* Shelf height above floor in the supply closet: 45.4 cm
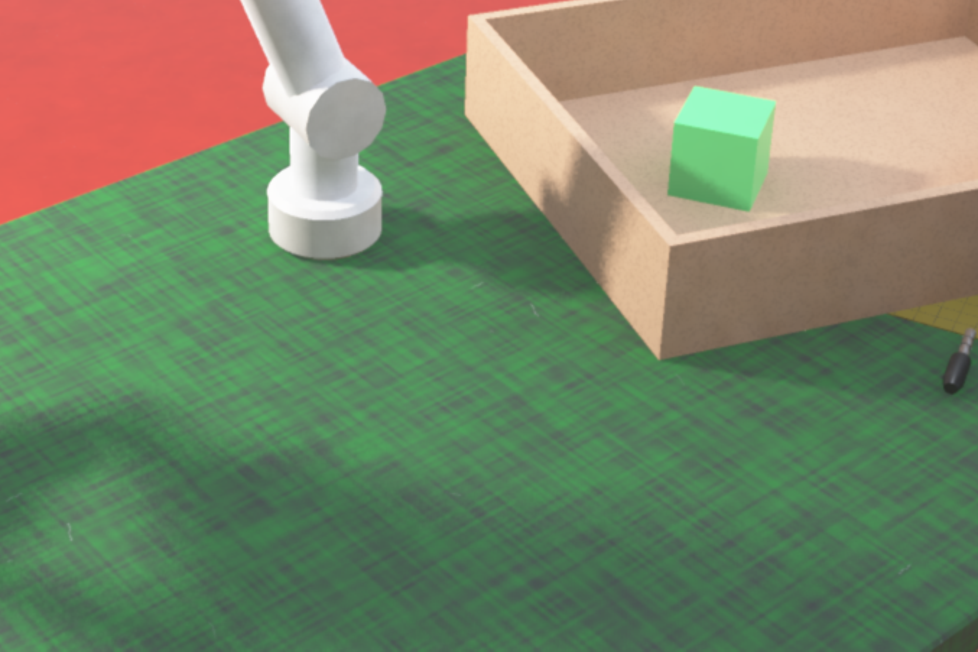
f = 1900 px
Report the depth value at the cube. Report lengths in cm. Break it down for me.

Physical size ≈ 6.1 cm
Opposite edges: (672, 140), (769, 157)
Size in the image = √((769 − 672)² + (157 − 140)²) = 98 px
Depth = focal length × physical size ÷ size in the image = 1900 × 6.1 ÷ 98 = 118.3 cm
